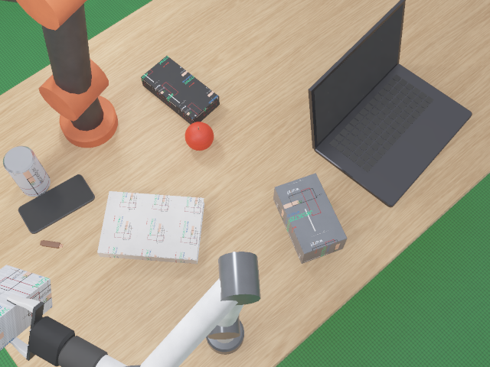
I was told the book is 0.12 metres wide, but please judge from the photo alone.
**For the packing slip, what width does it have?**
0.15 metres.

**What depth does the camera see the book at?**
1.3 metres.

